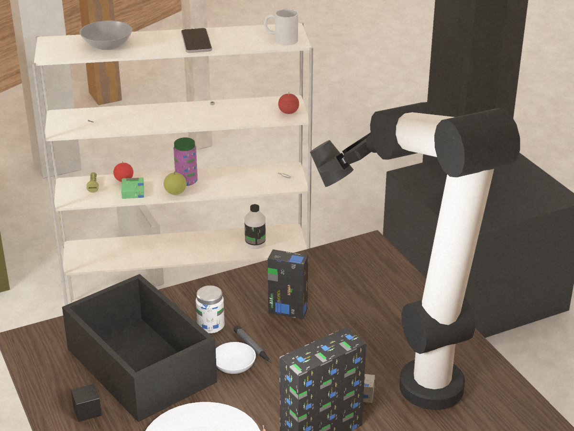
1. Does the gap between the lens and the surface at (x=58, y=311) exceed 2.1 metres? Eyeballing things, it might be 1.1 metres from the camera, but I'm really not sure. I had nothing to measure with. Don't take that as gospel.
Yes.
